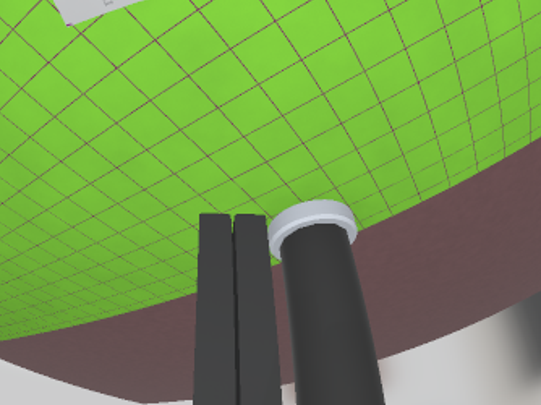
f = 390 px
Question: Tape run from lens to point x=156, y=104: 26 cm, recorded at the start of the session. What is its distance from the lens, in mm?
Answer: 260 mm.

